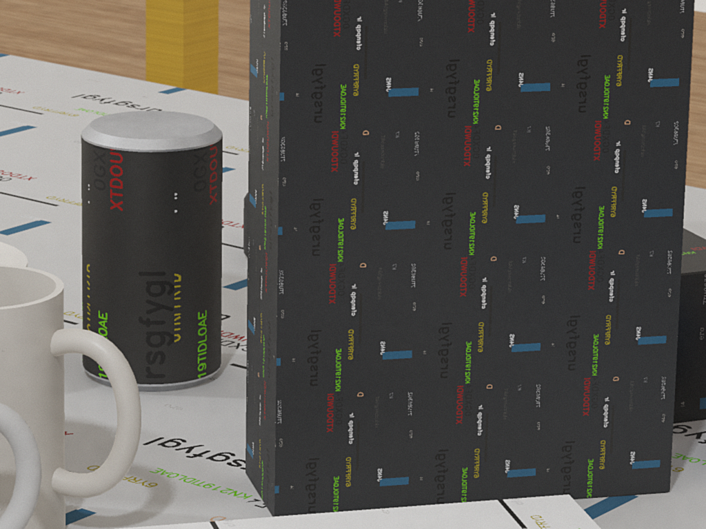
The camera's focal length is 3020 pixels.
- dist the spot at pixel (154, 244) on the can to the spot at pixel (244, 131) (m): 0.54
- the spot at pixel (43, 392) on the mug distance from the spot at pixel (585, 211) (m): 0.24
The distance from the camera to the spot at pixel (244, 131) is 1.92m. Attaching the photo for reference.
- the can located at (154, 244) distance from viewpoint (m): 1.39
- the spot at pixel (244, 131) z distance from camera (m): 1.92
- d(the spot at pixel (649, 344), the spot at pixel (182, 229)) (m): 0.24
